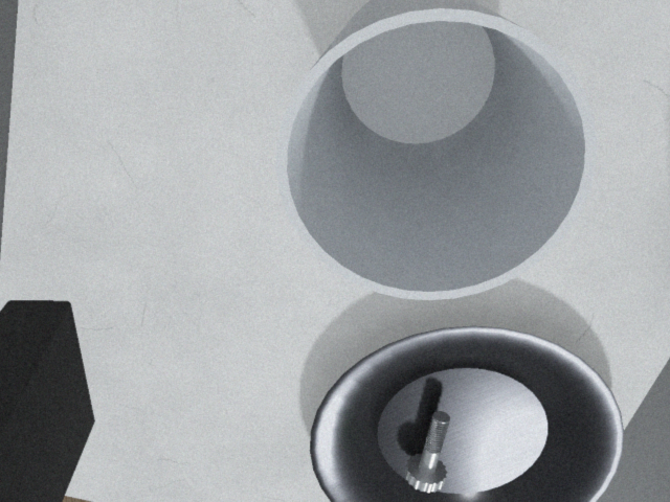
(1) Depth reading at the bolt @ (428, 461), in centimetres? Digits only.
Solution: 36.8
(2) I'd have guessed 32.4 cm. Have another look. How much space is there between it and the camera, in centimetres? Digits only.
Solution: 36.8
